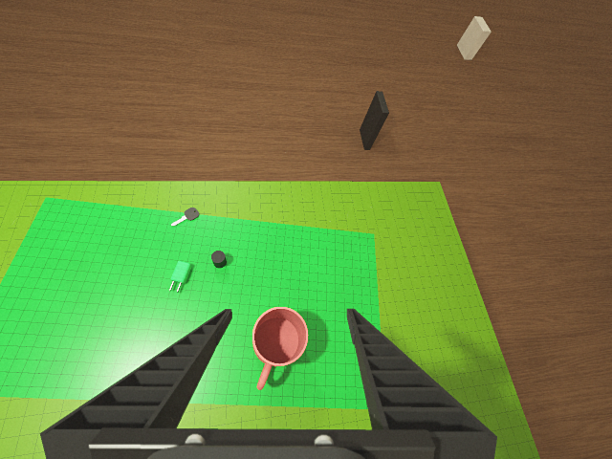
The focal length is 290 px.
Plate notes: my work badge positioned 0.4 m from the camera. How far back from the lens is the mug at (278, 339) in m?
0.509 metres
